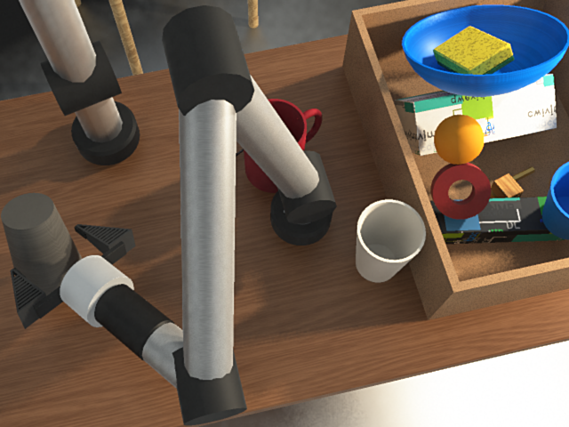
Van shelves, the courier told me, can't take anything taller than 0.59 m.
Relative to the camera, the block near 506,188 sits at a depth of 0.847 m.
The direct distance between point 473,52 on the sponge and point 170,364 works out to 0.527 m.
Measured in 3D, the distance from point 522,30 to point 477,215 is 0.259 m.
